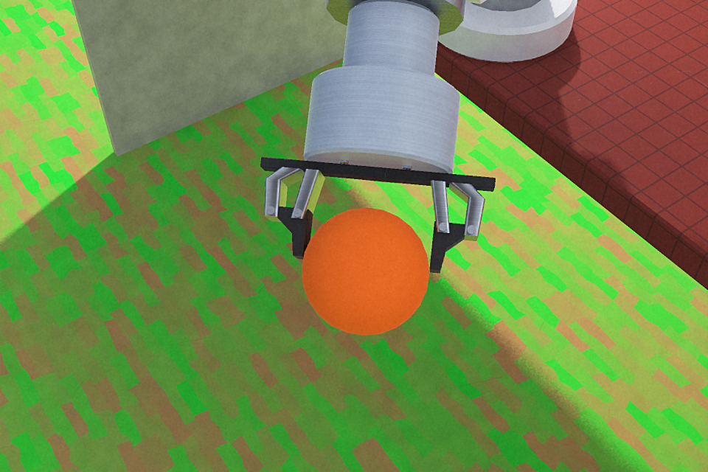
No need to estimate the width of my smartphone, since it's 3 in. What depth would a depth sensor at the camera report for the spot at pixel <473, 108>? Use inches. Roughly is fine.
Around 84 in

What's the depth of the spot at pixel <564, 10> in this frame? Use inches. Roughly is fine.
Around 29 in

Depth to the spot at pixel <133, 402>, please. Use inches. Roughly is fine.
Around 62 in

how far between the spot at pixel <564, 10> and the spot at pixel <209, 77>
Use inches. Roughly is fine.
Around 55 in

